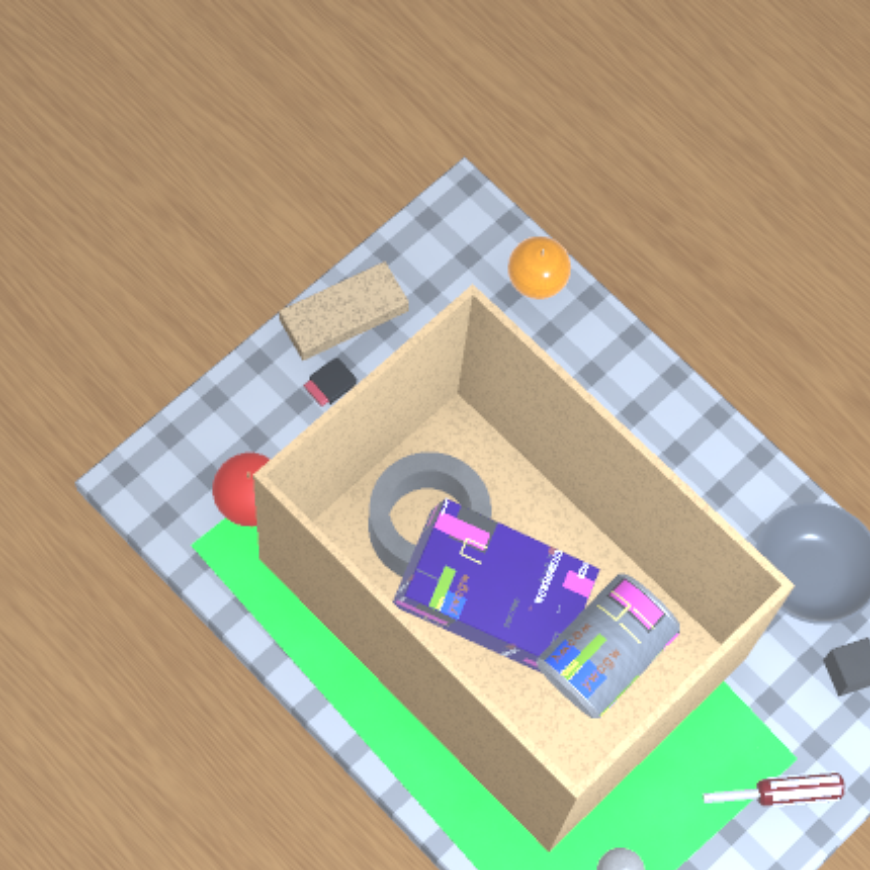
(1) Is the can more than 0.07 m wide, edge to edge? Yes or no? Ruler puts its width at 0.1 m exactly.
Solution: yes
